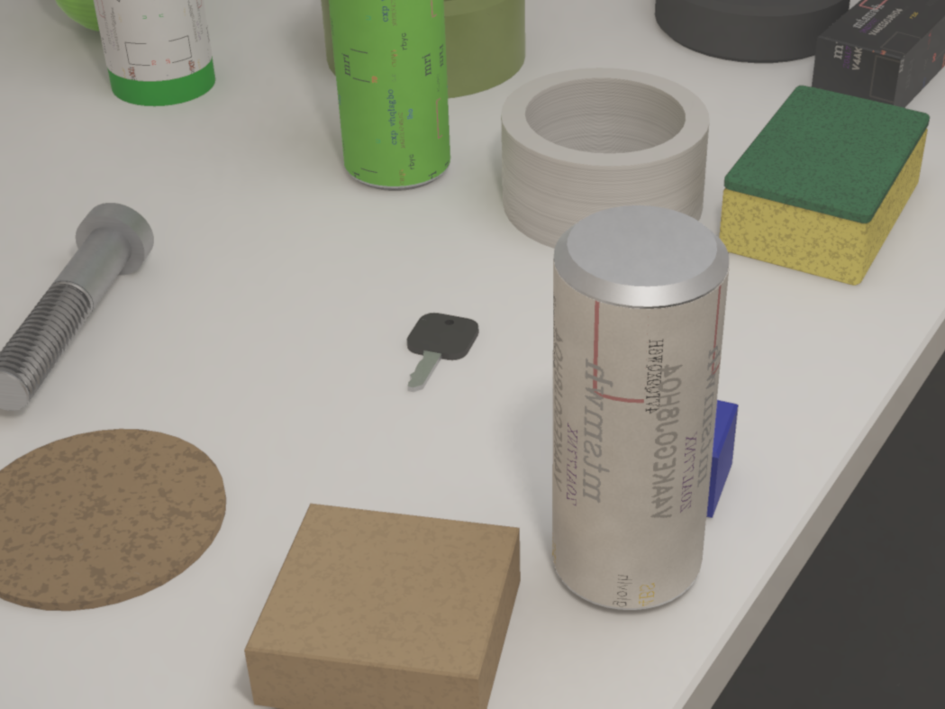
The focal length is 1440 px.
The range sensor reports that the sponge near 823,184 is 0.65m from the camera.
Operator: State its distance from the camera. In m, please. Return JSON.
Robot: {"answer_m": 0.65}
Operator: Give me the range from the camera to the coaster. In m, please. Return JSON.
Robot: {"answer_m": 0.514}
